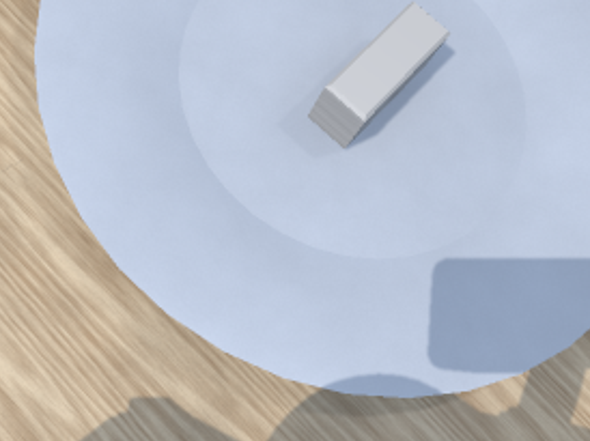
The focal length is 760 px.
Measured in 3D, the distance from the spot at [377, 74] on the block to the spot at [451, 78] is 0.05 m.
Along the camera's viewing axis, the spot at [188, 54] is 0.28 m out.
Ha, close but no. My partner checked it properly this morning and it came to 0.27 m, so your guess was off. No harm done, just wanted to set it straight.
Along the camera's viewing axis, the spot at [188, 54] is 0.27 m out.
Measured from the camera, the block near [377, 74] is 0.26 m away.
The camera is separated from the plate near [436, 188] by 0.28 m.
